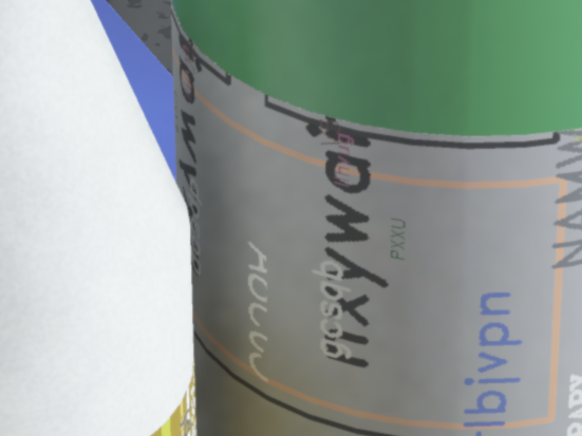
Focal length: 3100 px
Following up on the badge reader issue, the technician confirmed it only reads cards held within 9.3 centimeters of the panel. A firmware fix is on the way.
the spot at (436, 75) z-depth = 41.6 centimeters
